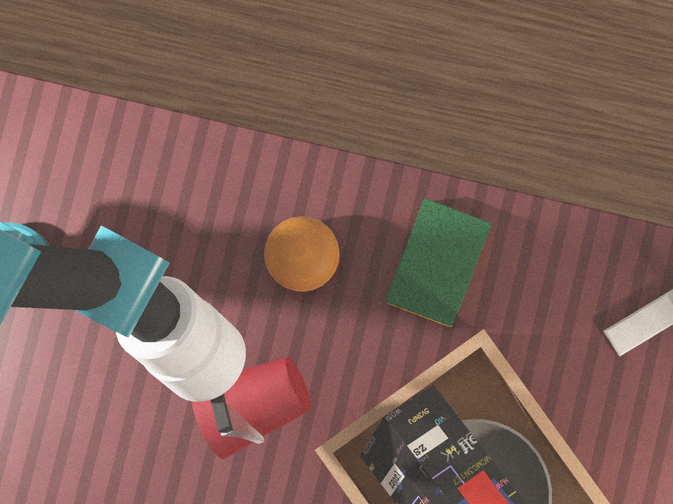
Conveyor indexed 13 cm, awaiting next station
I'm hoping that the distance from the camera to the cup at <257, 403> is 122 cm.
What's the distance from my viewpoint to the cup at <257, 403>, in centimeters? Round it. 163
